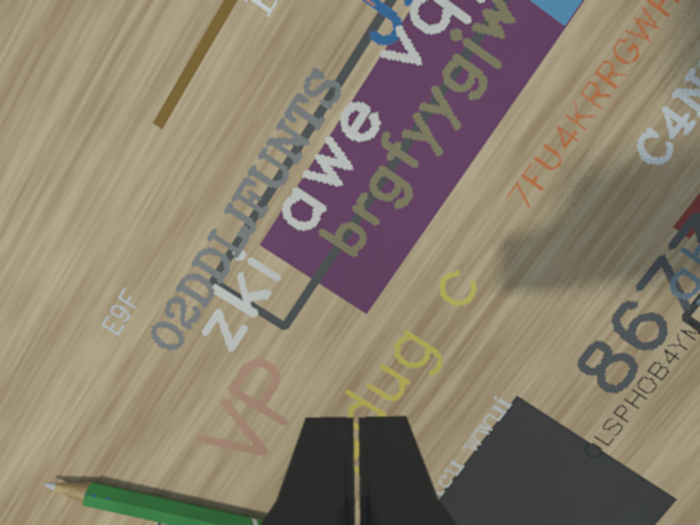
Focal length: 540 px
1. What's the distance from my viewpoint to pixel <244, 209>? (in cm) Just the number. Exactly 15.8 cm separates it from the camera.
15.8
